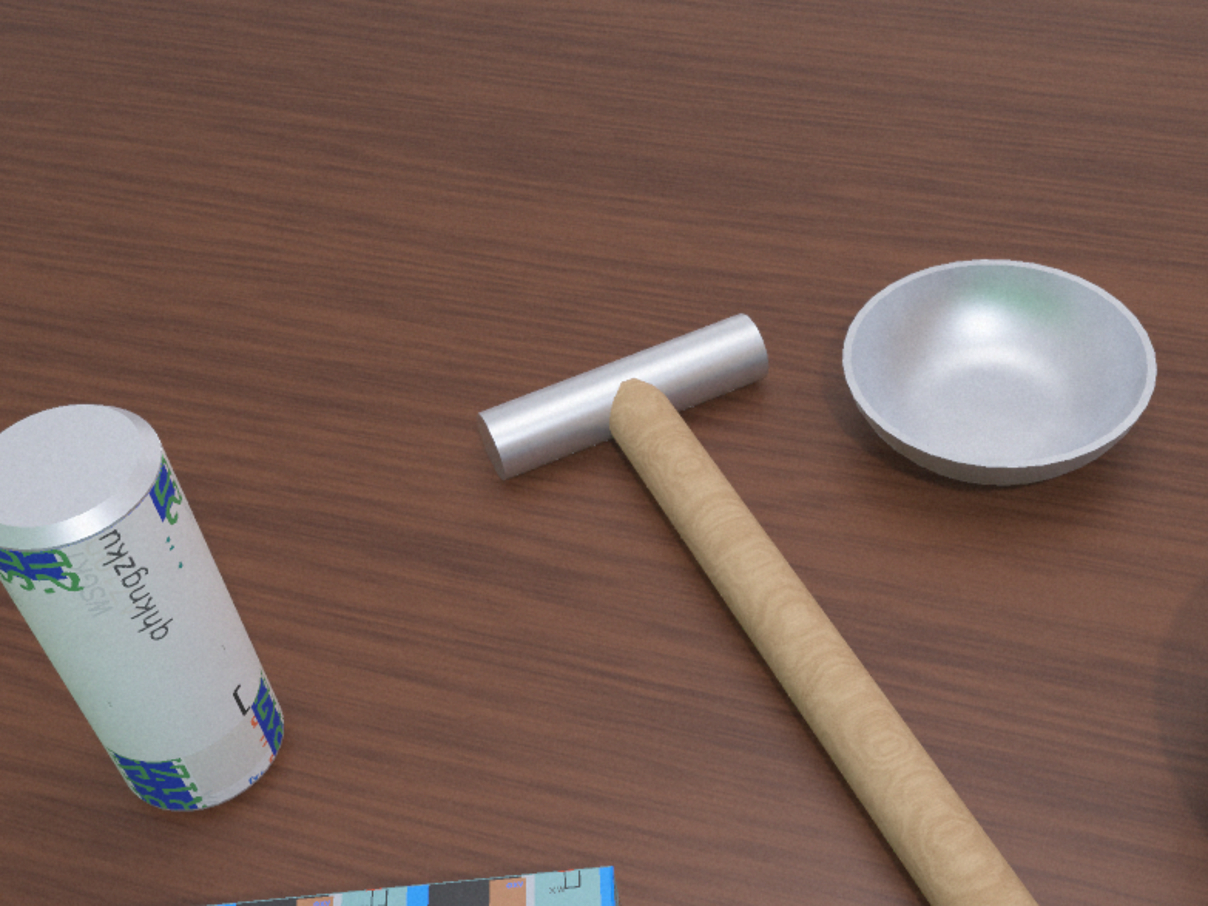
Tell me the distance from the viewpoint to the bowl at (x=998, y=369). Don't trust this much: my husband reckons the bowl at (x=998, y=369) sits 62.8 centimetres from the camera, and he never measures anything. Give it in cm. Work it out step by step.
Real size ≈ 11.1 cm
Edge pixels: (844, 371), (1156, 371)
Size in the image = 1156 − 844 = 312 px
Focal length ≈ 1540 px
Distance from the camera = focal length × real size ÷ size in the image = 1540 × 11.1 ÷ 312 = 54.8 cm
